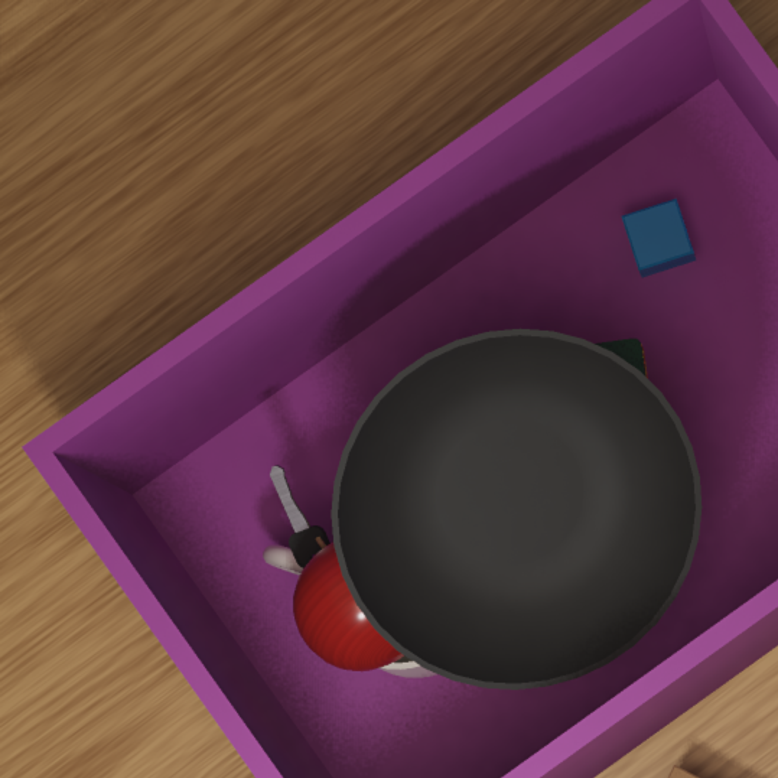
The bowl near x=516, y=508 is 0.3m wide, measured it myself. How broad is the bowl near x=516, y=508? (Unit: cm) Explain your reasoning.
Real span ≈ 30.0 cm (given)
So the width is 30.0 cm.
